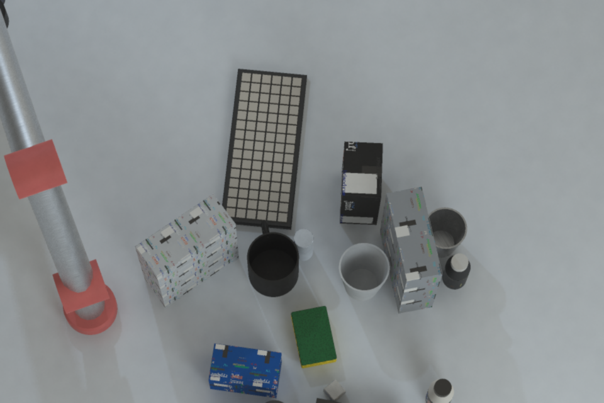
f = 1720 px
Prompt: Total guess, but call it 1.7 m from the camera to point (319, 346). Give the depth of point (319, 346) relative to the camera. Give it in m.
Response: 3

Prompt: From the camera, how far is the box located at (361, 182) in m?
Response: 3

